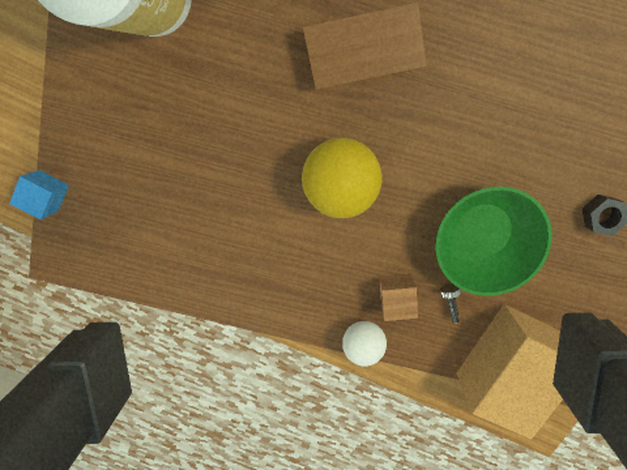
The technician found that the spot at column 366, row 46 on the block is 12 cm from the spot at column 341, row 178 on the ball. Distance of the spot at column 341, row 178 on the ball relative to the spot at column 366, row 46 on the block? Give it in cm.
12 cm
